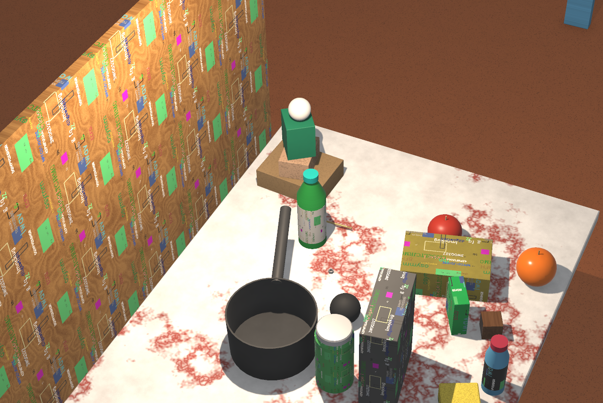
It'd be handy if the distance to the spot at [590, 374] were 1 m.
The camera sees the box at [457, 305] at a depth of 2.05 m.
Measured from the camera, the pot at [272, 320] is 2.14 m away.
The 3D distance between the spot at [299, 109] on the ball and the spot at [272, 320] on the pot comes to 0.44 m.
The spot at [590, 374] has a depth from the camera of 3.03 m.
